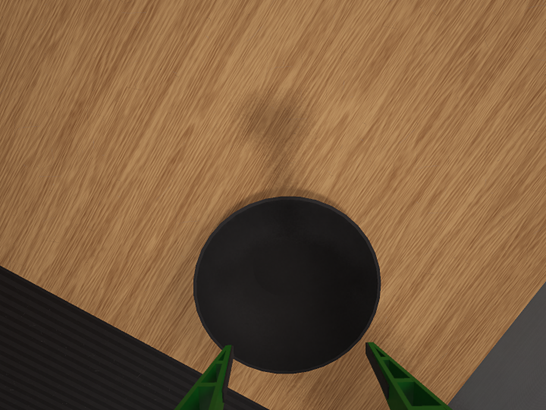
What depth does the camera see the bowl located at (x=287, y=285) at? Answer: The depth of the bowl located at (x=287, y=285) is 0.326 metres.
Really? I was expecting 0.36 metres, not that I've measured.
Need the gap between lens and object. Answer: The bowl located at (x=287, y=285) has a depth from the camera of 0.326 metres.
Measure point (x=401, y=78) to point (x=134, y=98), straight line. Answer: In the real scene, point (x=401, y=78) and point (x=134, y=98) are separated by 0.273 metres, point to point.
